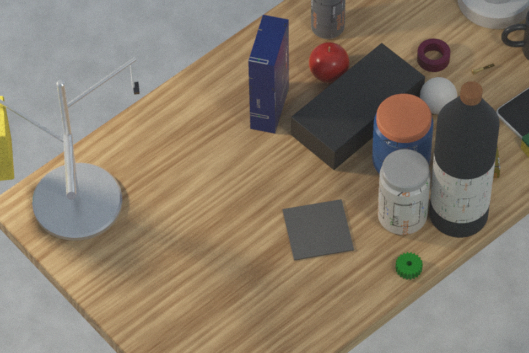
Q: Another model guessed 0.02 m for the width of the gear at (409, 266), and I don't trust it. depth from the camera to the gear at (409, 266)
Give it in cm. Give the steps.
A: True size ≈ 3.9 cm
Opposite edges: (395, 266), (422, 266)
Size in the image = 422 - 395 = 27 px
Focal length ≈ 2320 px
Depth = focal length × true size / size in the image = 2320 × 3.9 / 27 = 335.1 cm
